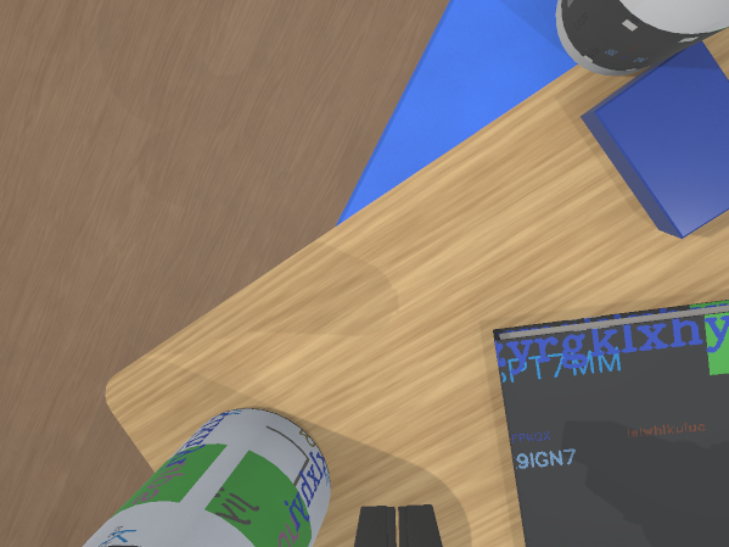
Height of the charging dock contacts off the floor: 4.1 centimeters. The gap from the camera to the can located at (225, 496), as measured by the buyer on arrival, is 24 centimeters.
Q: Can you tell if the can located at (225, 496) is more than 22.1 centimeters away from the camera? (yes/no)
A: Yes
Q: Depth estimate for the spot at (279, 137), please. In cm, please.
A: 110.5 centimeters
